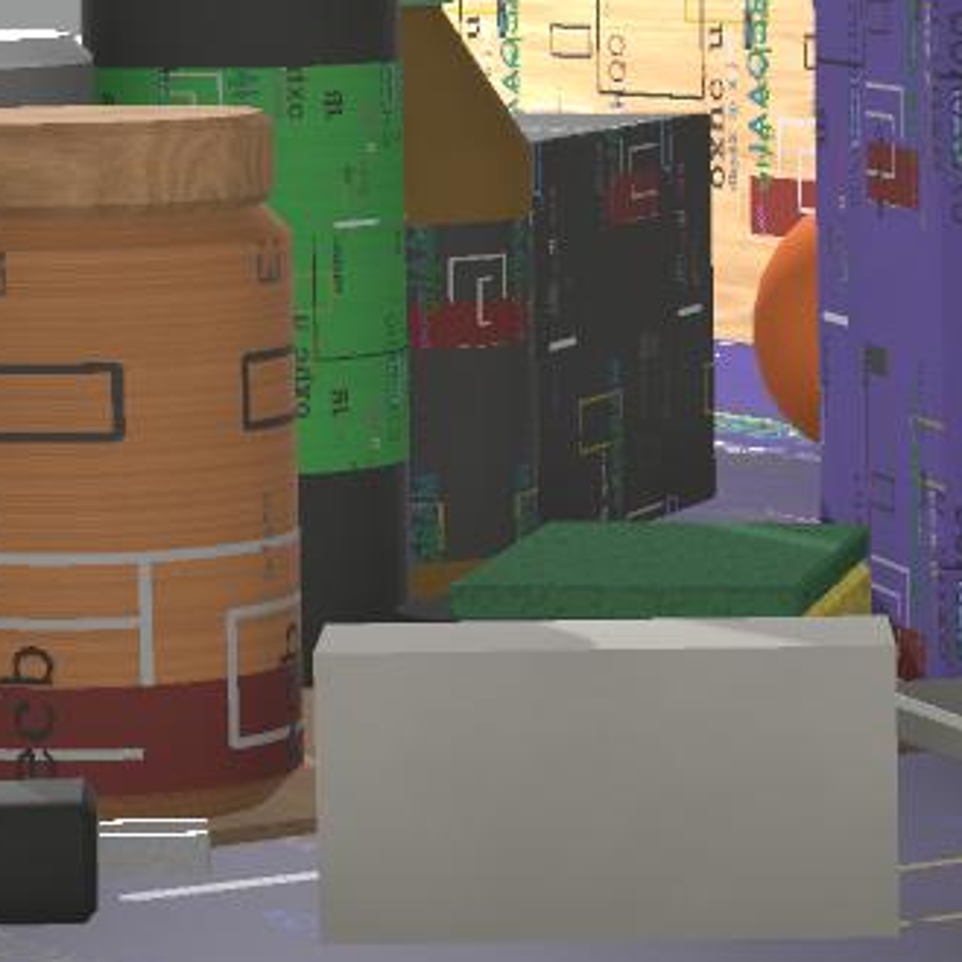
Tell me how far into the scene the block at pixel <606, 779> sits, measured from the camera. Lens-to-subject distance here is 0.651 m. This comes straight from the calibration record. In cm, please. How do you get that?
Depth = 65.1 cm (as stated)
Answer: 65.1 cm
